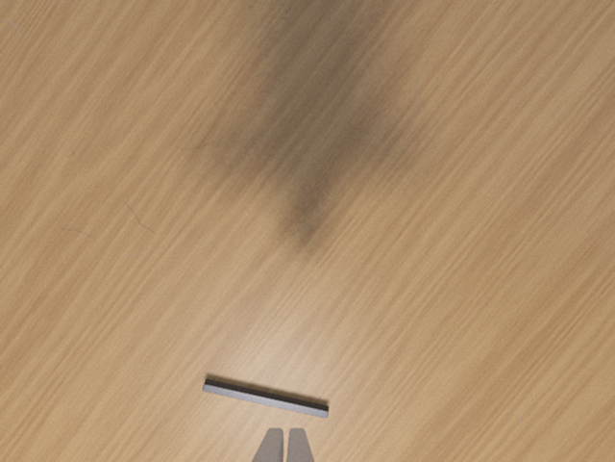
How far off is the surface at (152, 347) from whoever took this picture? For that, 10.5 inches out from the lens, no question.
10.5 inches
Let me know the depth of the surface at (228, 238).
10.3 inches
